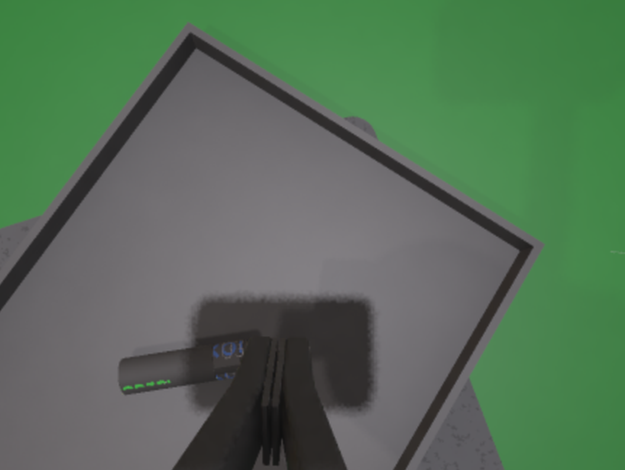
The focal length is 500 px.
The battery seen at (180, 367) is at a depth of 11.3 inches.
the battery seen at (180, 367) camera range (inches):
11.3
